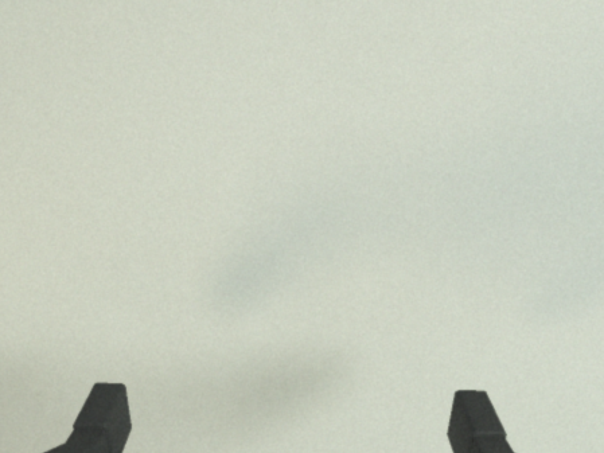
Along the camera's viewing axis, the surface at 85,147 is 0.144 meters out.
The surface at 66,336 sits 0.172 meters from the camera.
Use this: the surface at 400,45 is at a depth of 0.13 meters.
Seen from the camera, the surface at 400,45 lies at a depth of 0.13 meters.
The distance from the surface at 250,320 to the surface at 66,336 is 0.061 meters.
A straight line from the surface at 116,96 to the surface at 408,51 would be 0.075 meters long.
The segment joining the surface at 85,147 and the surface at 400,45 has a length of 0.087 meters.
